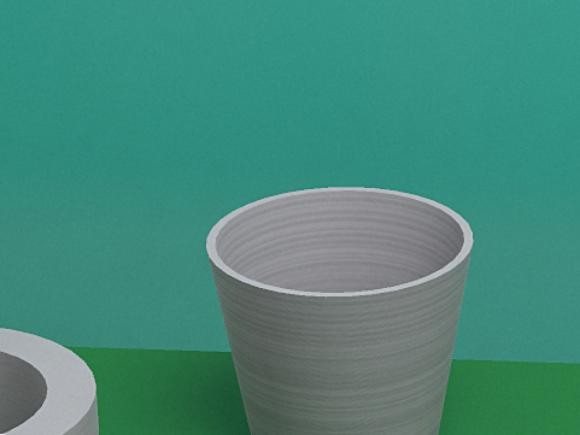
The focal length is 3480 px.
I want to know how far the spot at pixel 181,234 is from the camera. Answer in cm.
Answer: Roughly 136cm.
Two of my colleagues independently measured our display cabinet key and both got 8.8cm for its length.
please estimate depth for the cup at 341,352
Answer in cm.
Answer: It's about 113.6cm away.
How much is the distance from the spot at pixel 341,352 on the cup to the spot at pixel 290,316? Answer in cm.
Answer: Around 2.1cm, point to point.
